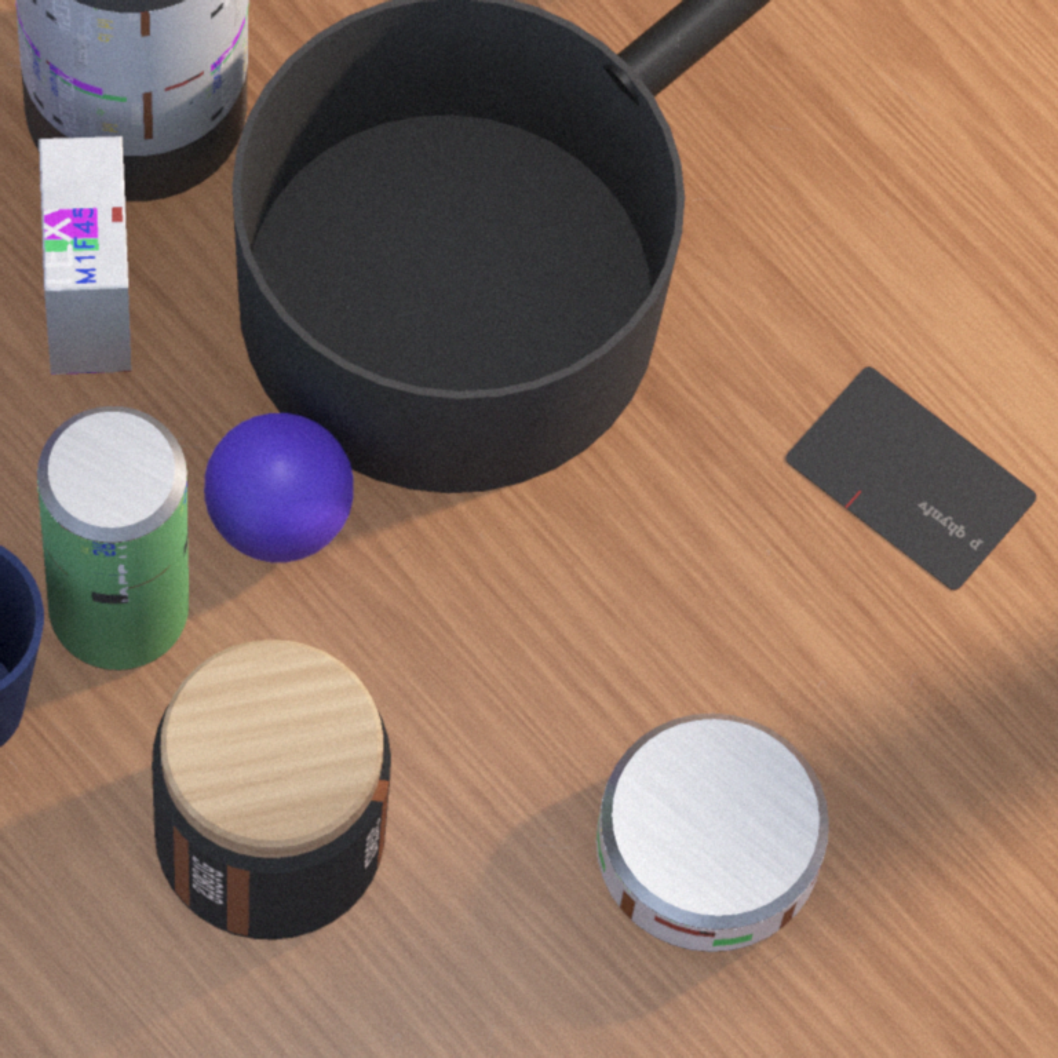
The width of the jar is 0.08 m.
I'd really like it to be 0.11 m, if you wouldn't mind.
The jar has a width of 0.08 m.
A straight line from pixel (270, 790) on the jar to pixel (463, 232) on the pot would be 0.3 m long.
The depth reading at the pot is 2.03 m.
